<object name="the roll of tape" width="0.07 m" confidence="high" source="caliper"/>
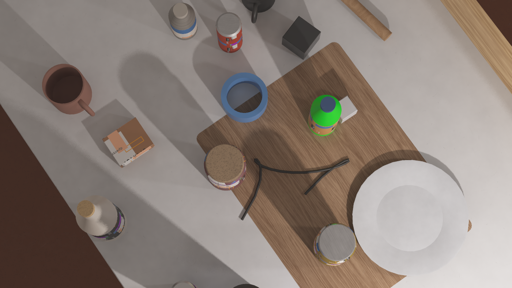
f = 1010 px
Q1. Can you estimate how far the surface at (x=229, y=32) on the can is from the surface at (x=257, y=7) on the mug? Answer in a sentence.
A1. It comes to 0.1 m.

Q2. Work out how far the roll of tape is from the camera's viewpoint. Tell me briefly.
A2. 1.54 m from the camera.

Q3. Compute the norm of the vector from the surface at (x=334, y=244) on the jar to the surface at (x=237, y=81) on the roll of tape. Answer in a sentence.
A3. I get 0.3 m.

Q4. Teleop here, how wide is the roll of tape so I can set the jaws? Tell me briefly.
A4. 0.07 m, going by the figure you gave.

